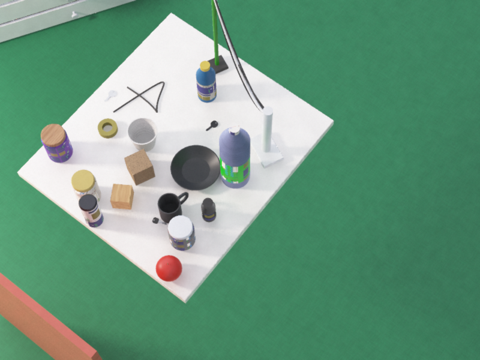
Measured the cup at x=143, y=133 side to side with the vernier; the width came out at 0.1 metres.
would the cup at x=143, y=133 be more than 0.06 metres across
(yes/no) yes
